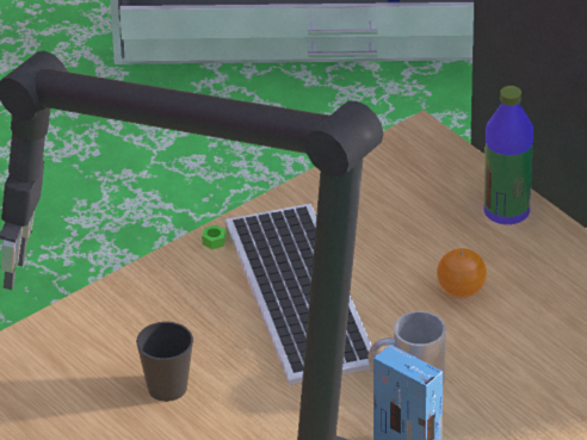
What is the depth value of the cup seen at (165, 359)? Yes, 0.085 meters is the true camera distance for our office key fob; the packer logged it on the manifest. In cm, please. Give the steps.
Real span ≈ 6.7 cm
Opposite edges: (141, 361), (190, 361)
Span in the image = 190 − 141 = 49 px
Focal length ≈ 3300 px
Distance = focal length × real span / span in the image = 3300 × 6.7 / 49 = 451.2 cm
